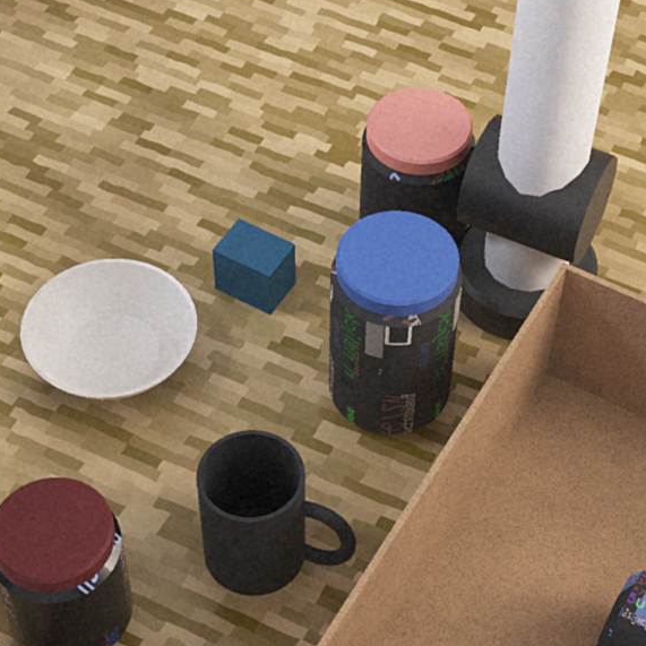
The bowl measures 0.12m across.
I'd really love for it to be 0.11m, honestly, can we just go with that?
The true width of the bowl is 0.12m.
